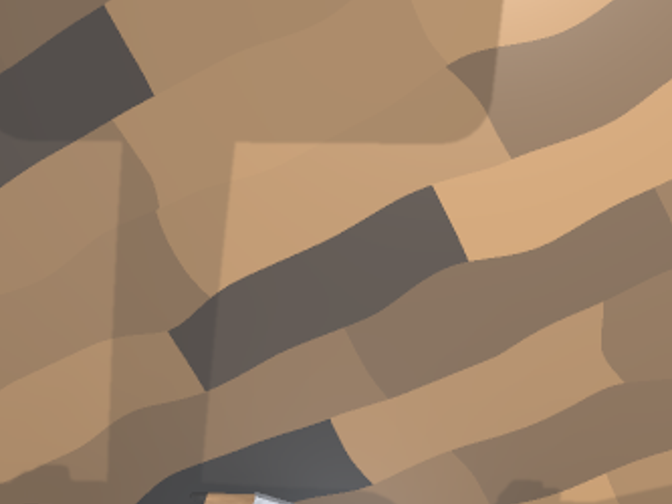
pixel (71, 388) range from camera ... 134 mm
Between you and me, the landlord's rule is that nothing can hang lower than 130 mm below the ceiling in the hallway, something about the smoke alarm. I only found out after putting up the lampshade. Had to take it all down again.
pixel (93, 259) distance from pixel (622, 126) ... 83 mm
